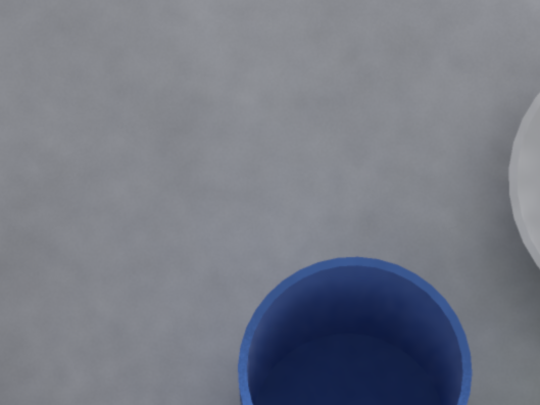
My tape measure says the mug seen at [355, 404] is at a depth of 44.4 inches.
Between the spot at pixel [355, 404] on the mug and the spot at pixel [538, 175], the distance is 5.1 inches.
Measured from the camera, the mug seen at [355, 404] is 44.4 inches away.
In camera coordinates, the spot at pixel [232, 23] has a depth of 46.6 inches.
